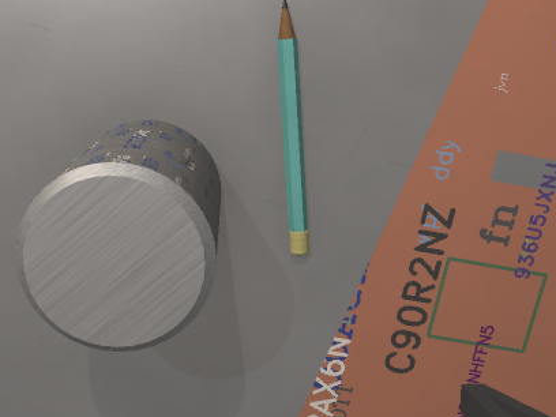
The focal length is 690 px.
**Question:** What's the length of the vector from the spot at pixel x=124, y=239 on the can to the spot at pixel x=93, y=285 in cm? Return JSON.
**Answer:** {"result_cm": 2.2}

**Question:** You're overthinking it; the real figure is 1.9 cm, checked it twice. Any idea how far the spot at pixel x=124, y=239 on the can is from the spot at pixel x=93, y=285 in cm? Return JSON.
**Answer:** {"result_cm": 1.9}

